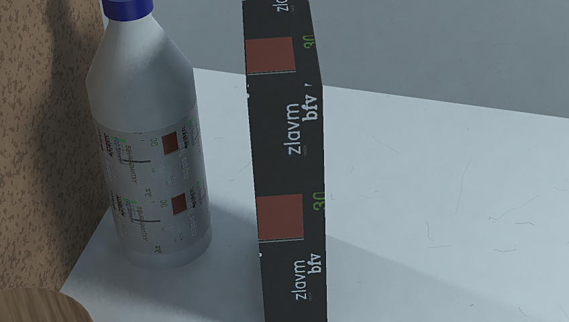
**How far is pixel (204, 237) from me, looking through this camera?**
Around 67.4 cm.

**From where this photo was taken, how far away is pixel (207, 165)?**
Around 75.6 cm.

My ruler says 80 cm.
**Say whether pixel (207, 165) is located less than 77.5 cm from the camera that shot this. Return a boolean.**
False

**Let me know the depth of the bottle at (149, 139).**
Around 63.1 cm.

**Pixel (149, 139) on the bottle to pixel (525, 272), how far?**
Around 28.4 cm.

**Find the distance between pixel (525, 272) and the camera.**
Around 69 cm.

